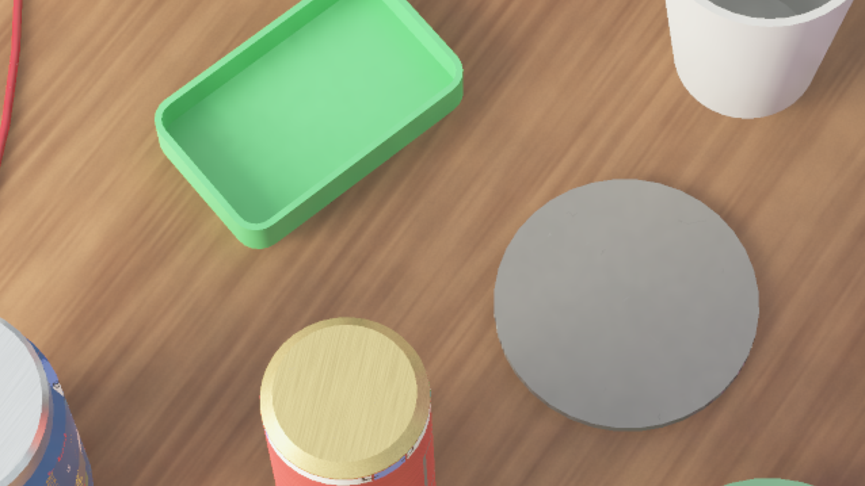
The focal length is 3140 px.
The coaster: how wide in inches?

3.7 inches

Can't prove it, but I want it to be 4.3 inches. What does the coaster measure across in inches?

3.7 inches

